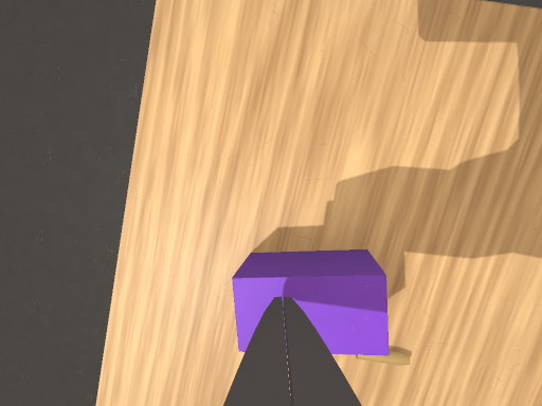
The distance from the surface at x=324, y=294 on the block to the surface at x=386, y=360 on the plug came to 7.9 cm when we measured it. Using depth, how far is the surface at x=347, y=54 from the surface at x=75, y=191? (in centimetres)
116.7 cm
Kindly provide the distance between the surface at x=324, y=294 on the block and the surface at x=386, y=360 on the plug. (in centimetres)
7.9 cm
